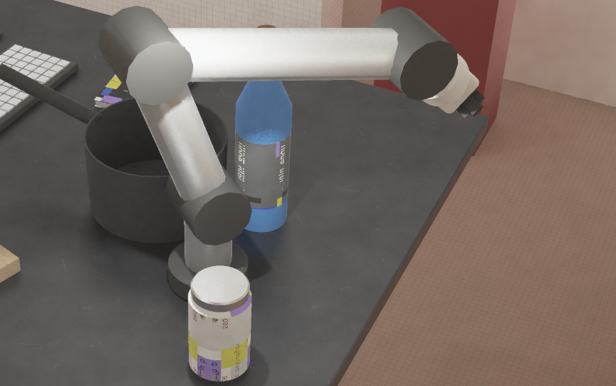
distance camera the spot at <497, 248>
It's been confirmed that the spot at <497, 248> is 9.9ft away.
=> 9.9ft
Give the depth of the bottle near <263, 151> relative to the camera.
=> 5.5ft
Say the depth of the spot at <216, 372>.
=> 5ft
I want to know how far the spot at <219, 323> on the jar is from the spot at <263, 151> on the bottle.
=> 1ft
